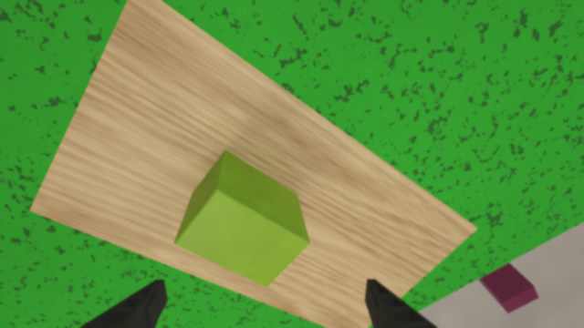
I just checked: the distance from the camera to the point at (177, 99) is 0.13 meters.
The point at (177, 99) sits 0.13 meters from the camera.
